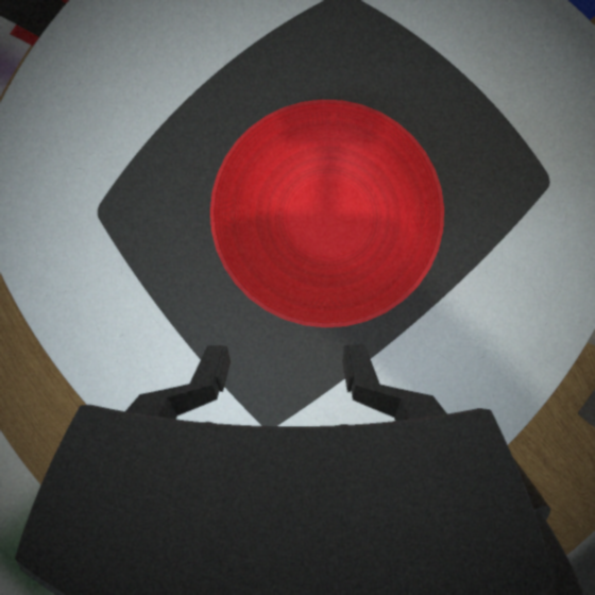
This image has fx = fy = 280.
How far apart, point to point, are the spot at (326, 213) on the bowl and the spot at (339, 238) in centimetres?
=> Approximately 2.6 centimeters
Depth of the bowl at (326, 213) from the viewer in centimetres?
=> Approximately 25.1 centimeters
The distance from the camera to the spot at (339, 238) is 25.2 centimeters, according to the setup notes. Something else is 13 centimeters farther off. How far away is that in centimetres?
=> 38.2 centimeters
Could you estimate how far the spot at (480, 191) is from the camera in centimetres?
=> Approximately 22.8 centimeters
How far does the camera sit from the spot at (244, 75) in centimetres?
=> Approximately 24.4 centimeters
